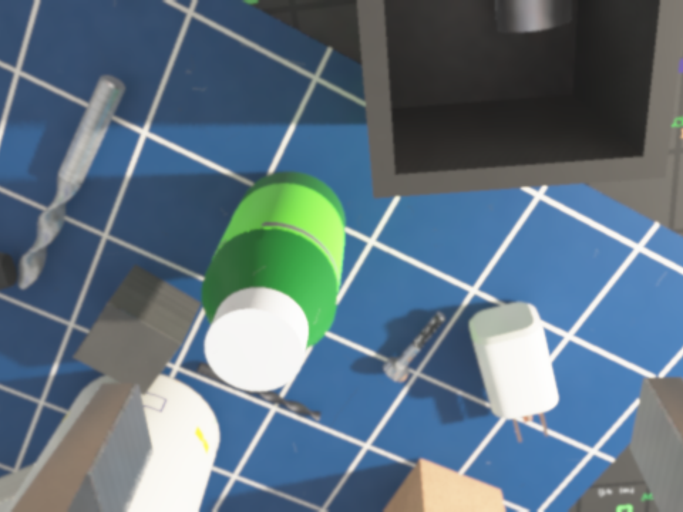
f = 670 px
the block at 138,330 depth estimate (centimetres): 28
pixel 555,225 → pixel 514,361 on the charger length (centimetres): 6
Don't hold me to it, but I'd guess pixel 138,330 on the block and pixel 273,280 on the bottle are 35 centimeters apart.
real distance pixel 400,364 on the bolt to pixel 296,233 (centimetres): 11
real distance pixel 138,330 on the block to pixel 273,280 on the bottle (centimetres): 10
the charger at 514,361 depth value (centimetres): 29
